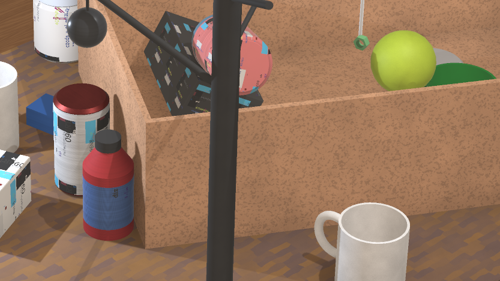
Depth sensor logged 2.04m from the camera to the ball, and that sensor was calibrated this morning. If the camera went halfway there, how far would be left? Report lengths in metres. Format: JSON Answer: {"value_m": 1.02}
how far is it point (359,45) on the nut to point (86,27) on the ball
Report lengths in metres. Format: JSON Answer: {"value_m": 0.28}
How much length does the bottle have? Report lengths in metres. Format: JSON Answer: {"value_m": 0.13}
